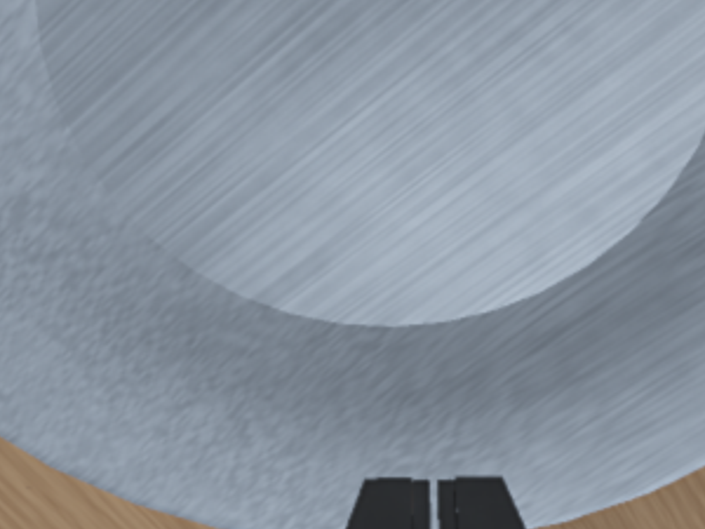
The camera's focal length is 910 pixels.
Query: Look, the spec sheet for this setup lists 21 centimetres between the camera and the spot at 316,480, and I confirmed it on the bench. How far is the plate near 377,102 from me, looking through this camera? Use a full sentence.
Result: The range from the camera to the plate near 377,102 is 17 centimetres.
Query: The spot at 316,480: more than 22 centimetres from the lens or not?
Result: No
